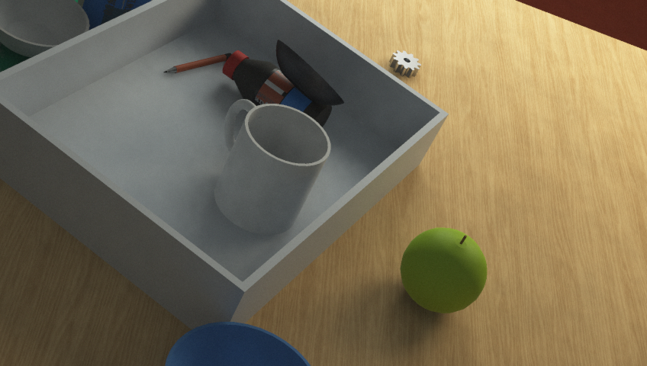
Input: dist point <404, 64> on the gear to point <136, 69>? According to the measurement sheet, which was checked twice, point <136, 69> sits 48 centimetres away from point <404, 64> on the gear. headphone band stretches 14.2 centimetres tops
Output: 48 centimetres.
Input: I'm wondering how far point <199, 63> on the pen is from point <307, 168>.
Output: 35.4 centimetres.
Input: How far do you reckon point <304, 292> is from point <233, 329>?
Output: 17.8 centimetres.
